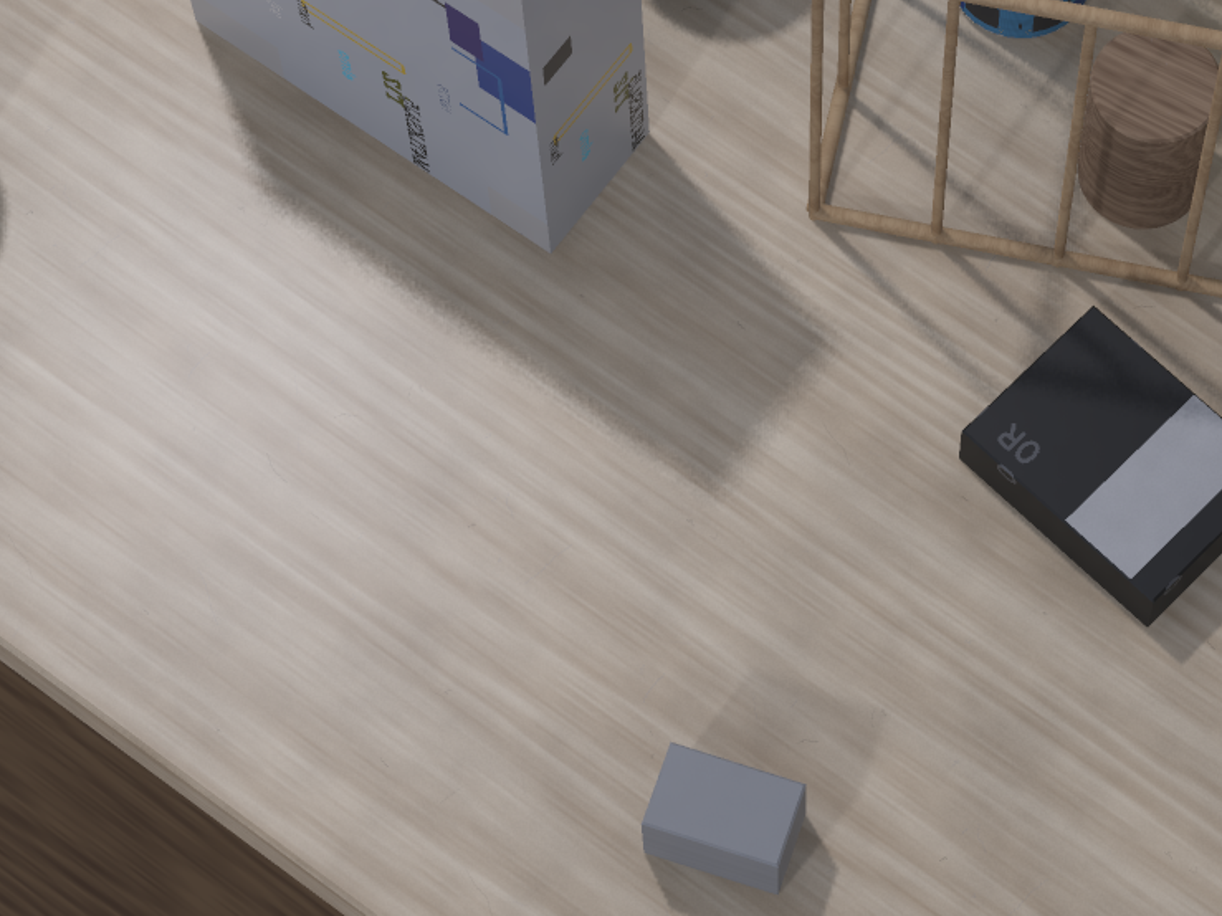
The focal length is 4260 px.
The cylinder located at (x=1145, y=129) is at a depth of 1.5 m.
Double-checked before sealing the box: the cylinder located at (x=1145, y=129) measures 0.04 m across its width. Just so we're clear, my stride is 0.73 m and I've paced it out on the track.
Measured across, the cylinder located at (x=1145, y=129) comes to 0.04 m.
